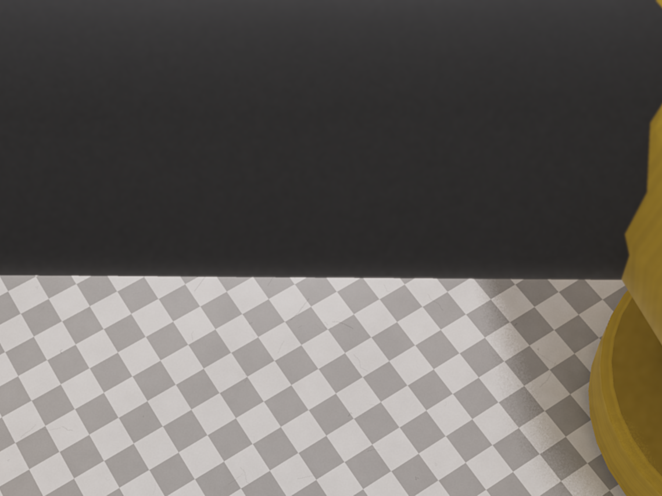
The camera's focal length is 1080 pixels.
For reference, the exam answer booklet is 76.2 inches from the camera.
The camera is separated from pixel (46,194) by 9.5 inches.
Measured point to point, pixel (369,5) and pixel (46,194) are 3.3 inches apart.
